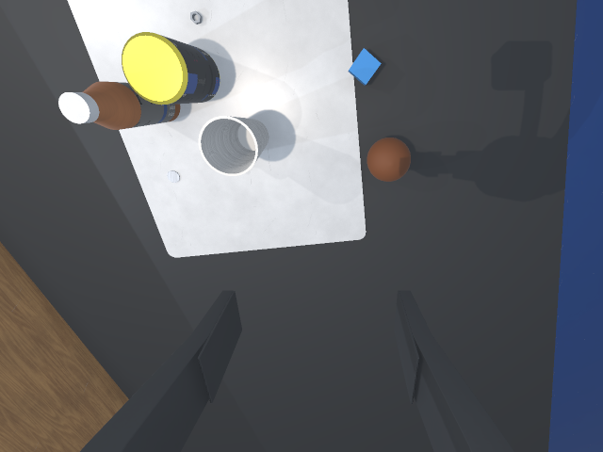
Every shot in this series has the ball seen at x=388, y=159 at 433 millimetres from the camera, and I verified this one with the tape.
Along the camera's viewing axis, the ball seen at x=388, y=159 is 433 millimetres out.
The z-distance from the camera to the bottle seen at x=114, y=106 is 381 millimetres.
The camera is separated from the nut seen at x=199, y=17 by 447 millimetres.
